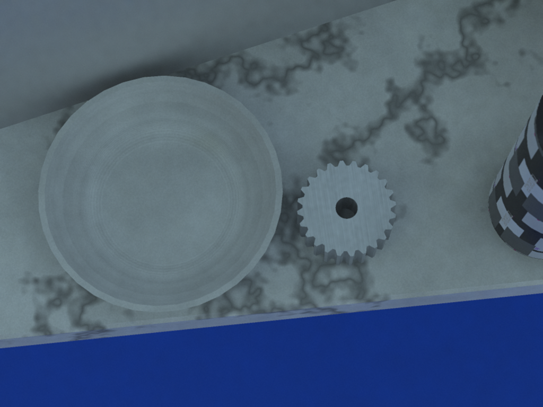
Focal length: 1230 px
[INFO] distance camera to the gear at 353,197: 58.1 cm.
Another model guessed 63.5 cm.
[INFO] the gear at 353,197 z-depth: 58.1 cm.
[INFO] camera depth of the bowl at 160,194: 60.2 cm.
